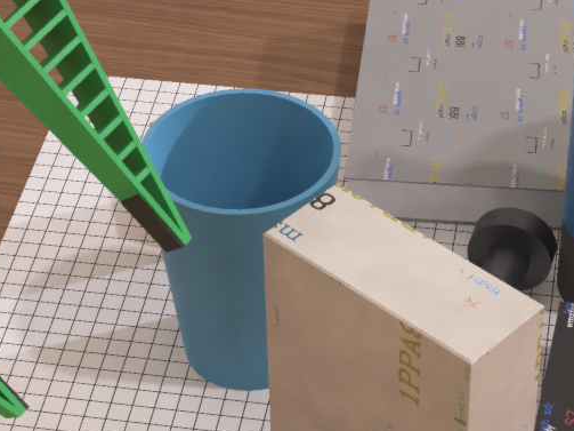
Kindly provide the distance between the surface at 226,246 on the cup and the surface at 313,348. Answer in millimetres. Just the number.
94
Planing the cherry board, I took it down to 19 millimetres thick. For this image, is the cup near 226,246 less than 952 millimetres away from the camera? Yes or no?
yes
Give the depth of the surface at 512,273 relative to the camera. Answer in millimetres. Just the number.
859
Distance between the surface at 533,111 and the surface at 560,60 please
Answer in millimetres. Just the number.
45
